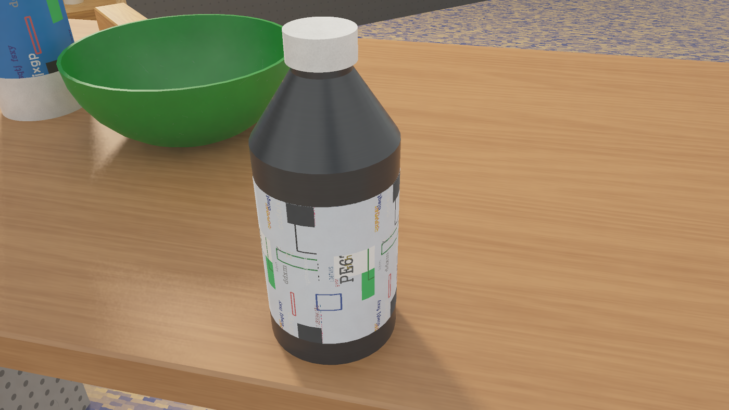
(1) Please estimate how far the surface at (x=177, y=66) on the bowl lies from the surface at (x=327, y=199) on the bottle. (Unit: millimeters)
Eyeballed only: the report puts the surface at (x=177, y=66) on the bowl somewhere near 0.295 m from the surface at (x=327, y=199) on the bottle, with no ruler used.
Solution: about 383 millimetres
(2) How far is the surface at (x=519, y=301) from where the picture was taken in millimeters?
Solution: about 333 millimetres
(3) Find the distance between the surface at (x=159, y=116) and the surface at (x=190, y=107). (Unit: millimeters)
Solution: about 23 millimetres
